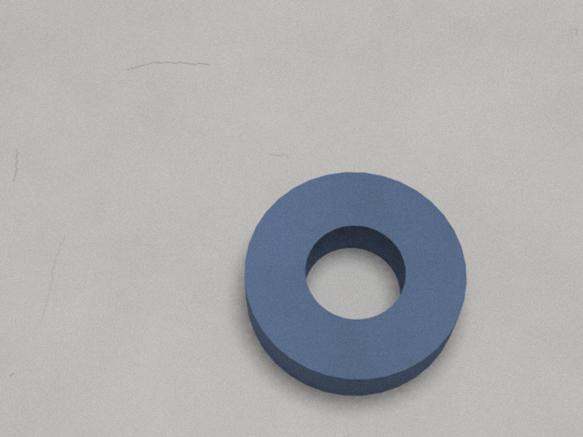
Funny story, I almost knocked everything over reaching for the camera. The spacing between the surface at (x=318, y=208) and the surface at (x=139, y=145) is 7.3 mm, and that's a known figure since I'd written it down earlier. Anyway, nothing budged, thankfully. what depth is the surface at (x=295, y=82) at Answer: 40.8 cm
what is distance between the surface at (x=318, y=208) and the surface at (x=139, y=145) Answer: 7.3 mm can't be right. It looks like about 7.3 cm.
